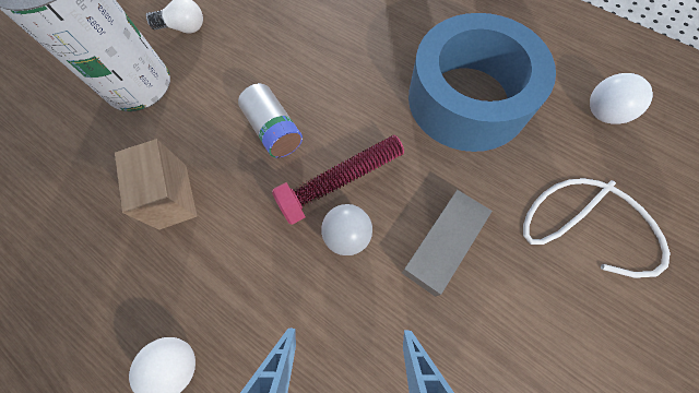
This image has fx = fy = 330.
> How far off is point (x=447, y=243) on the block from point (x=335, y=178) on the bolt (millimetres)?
Looks like 101 mm.
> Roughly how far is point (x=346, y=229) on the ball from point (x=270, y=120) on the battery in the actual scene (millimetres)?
Somewhere around 118 mm.
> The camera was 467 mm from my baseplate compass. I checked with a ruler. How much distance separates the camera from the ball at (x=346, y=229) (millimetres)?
Depth: 241 mm.
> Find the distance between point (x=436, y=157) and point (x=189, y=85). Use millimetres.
About 257 mm apart.
